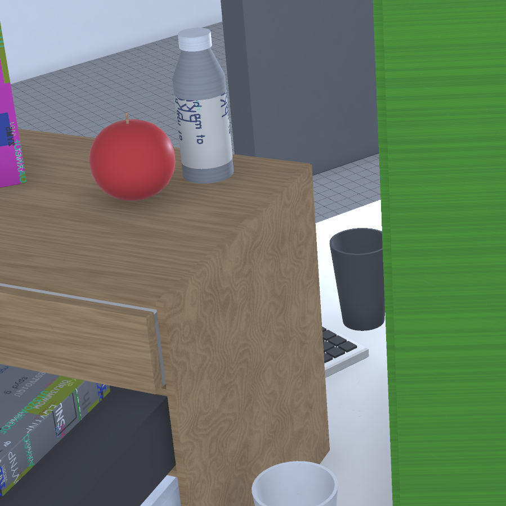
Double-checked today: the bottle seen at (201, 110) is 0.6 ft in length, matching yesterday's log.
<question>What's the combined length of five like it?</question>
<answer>3 ft</answer>
